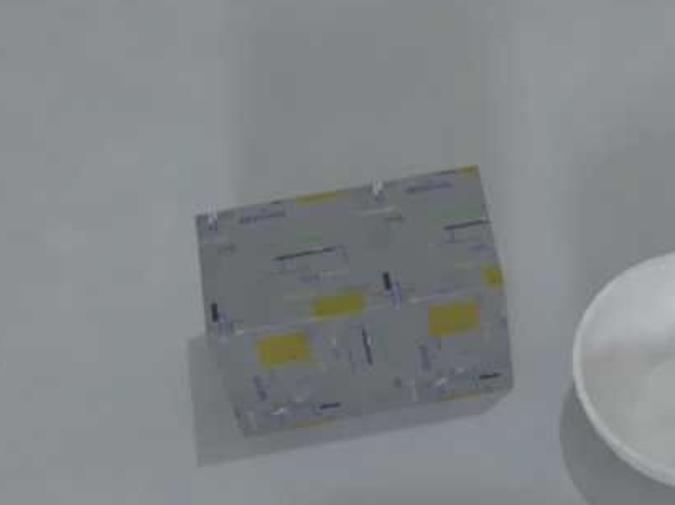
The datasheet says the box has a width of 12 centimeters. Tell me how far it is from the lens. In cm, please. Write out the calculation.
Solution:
Actual size = 12.0 cm (your figure)
Opposite edges: (206, 328), (501, 276)
Size in the image = √((501 − 206)² + (328 − 276)²) = 300 px
Focal length ≈ 1590 px
Distance from the camera = focal length × actual size / size in the image = 1590 × 12.0 / 300 = 63.6 cm
